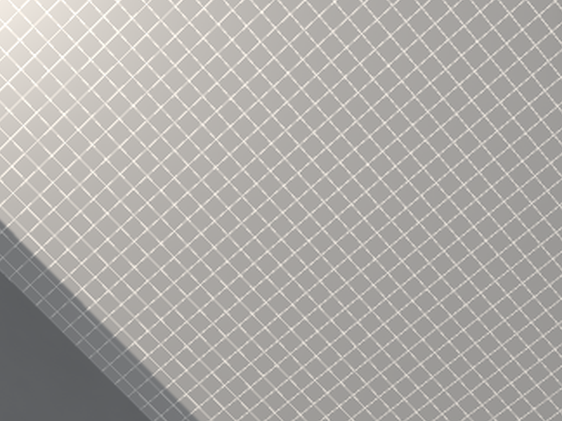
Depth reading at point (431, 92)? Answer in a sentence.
The z-distance from the camera to point (431, 92) is 36 centimetres.
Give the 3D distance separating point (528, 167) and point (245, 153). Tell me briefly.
Straight-line distance, point (528, 167) to point (245, 153): 13.6 centimetres.
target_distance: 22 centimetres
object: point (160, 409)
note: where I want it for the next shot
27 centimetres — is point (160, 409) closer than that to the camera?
nope
